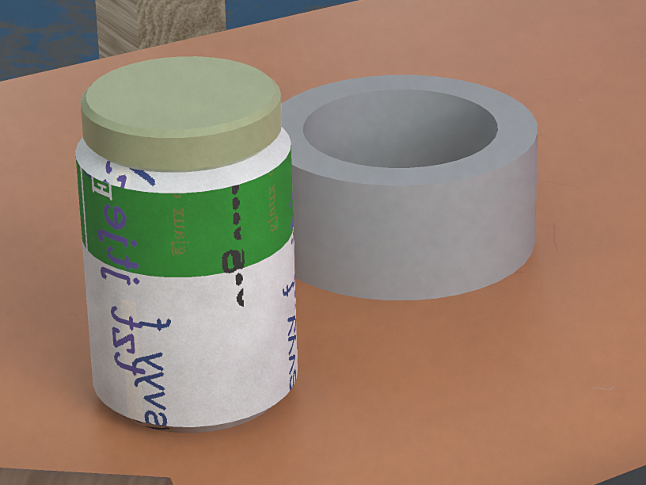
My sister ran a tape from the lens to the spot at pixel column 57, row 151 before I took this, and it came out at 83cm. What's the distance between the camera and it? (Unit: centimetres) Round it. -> 83cm
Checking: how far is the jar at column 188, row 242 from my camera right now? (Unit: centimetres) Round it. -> 62cm
